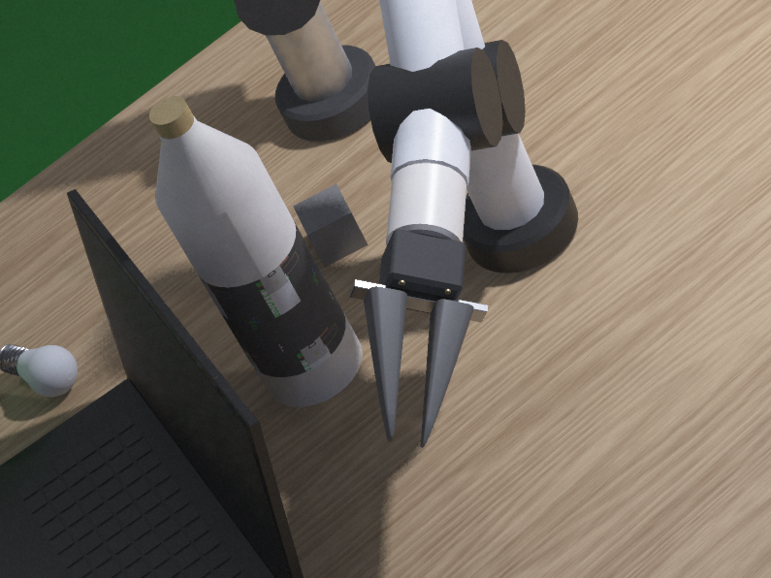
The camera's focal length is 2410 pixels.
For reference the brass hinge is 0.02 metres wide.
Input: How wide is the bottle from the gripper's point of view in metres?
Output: about 0.09 metres
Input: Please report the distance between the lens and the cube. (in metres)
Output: about 2.09 metres
